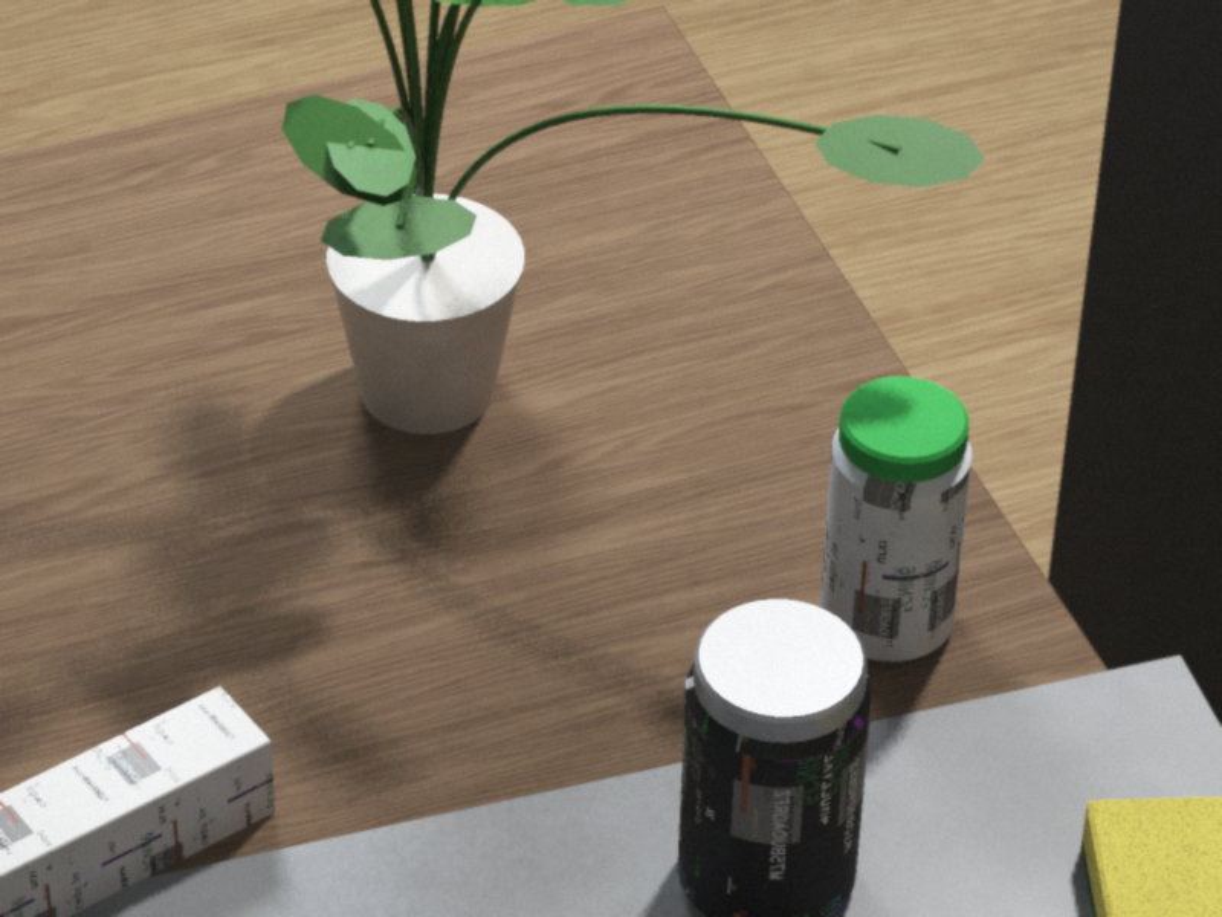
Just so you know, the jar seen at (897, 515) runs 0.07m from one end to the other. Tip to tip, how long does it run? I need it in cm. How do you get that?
Real size ~ 7.0 cm (given)
There's nothing to calculate: the length is 7.0 cm.
